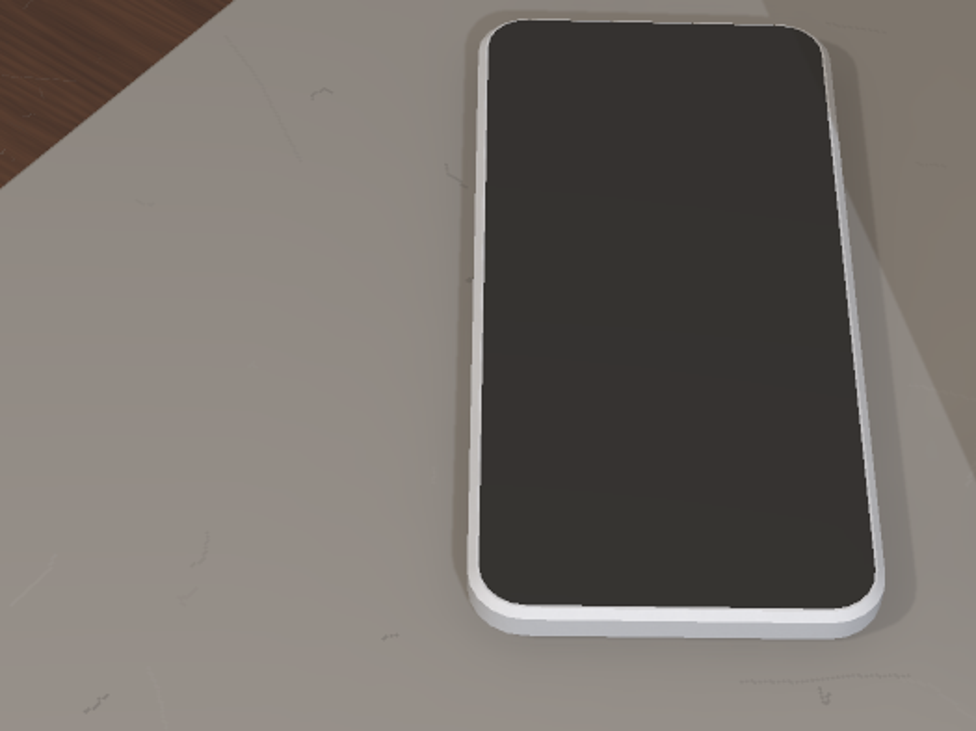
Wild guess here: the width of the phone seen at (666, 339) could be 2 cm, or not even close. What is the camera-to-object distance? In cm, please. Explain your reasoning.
Real span ≈ 7.3 cm
Edge pixels: (472, 326), (857, 332)
Apparent span = sqrt((857 - 472)^2 + (332 - 326)^2) = 385 px
Focal length ≈ 2440 px
Depth = focal length * real span / apparent span = 2440 * 7.3 / 385 = 46.3 cm
